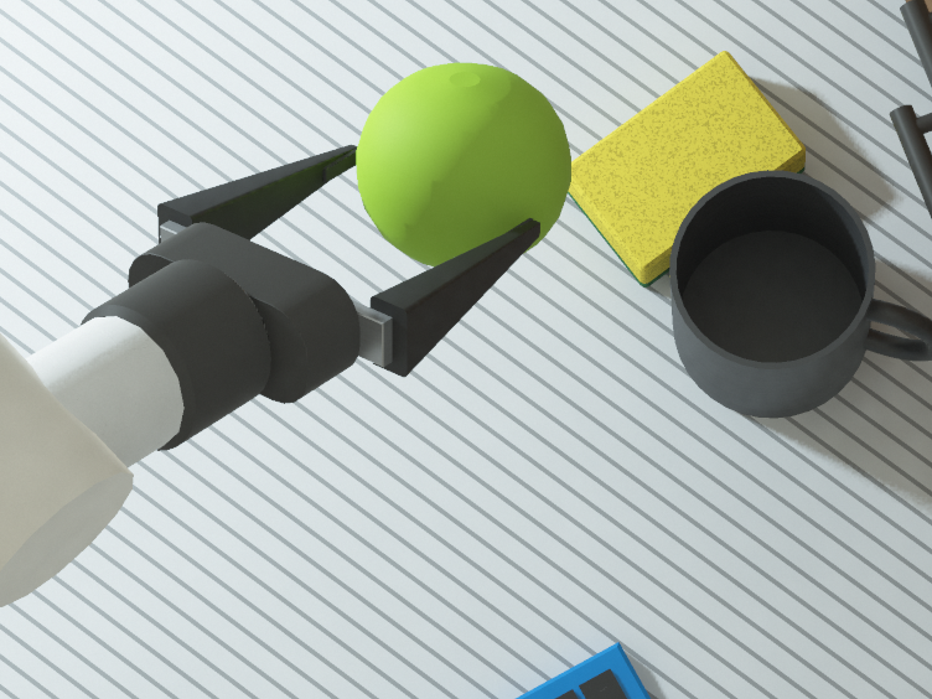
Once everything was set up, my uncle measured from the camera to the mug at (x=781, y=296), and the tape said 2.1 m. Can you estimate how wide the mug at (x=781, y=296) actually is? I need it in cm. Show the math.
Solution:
Depth ~ 210.0 cm (from the question)
Edges: (688, 374), (869, 241)
Apparent span = sqrt((869 - 688)**2 + (374 - 241)**2) = 225 px
Focal length ~ 4770 px
Real span = depth * apparent span / focal length = 210.0 * 225 / 4770 = 9.9 cm
